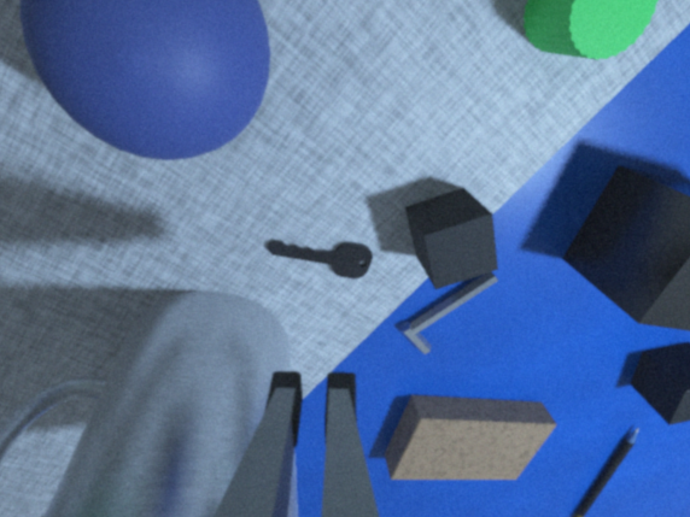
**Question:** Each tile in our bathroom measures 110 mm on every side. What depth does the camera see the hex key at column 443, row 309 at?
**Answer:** 230 mm

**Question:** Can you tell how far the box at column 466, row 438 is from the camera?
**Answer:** 276 mm

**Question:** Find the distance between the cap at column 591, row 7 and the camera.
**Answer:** 137 mm

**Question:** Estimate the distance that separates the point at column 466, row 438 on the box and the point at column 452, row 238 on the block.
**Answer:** 168 mm

